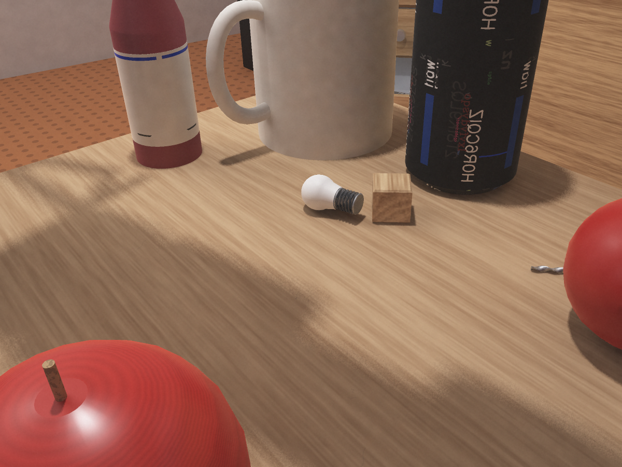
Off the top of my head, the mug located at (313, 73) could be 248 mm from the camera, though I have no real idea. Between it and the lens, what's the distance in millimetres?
345 mm
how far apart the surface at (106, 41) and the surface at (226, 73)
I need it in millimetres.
601 mm
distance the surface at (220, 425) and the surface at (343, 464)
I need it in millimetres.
69 mm
